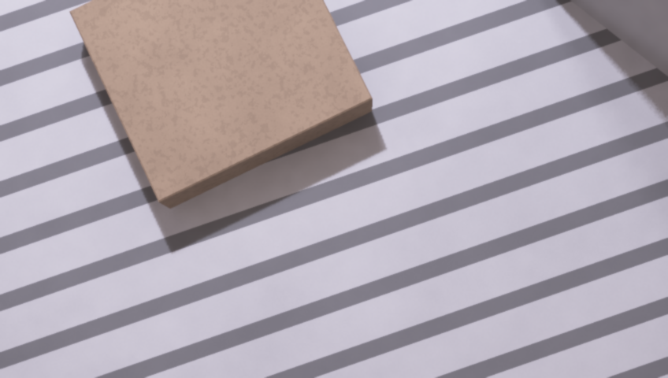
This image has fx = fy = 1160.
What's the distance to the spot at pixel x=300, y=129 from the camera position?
0.6 meters
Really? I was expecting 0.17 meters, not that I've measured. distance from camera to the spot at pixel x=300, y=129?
0.6 meters
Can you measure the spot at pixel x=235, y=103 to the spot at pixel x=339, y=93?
0.055 meters
